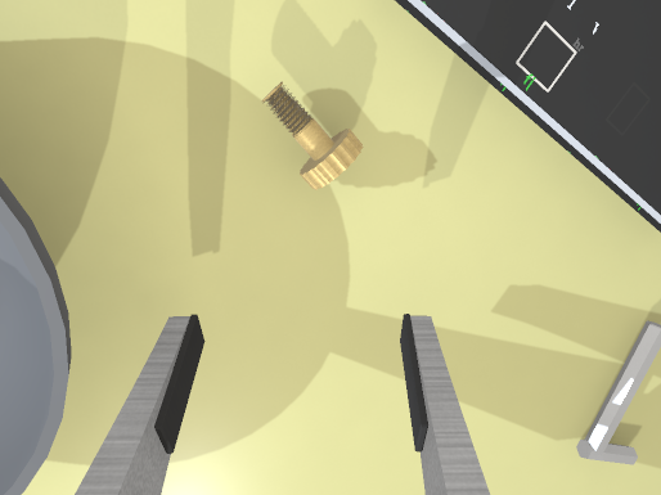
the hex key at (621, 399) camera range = 186 millimetres
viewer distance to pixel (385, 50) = 137 millimetres
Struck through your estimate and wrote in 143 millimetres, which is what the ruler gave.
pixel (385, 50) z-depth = 143 millimetres
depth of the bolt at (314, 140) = 134 millimetres
